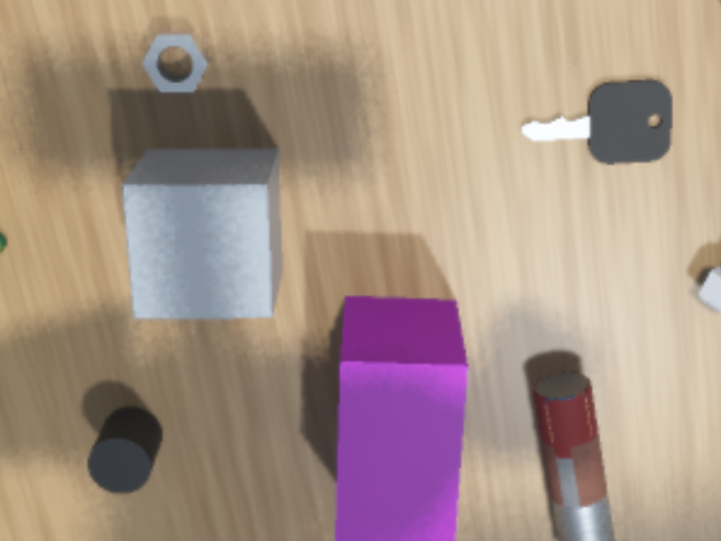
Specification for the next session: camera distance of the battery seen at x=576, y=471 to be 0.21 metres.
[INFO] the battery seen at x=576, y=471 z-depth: 0.362 metres
